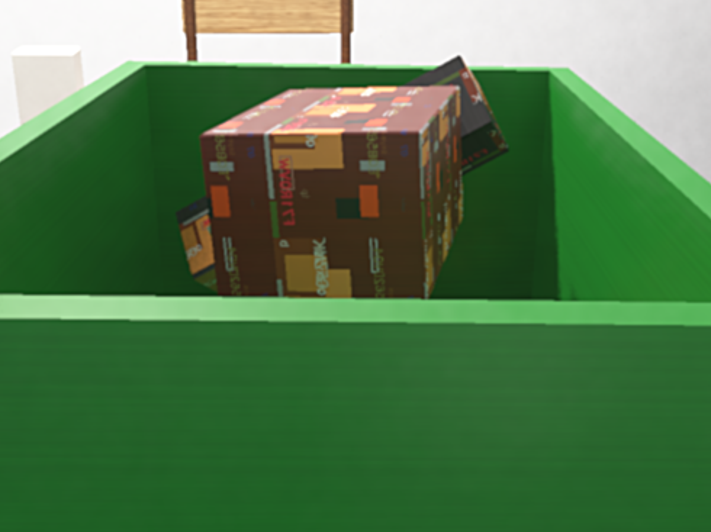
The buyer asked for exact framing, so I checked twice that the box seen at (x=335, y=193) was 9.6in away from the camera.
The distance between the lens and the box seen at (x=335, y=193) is 9.6in.
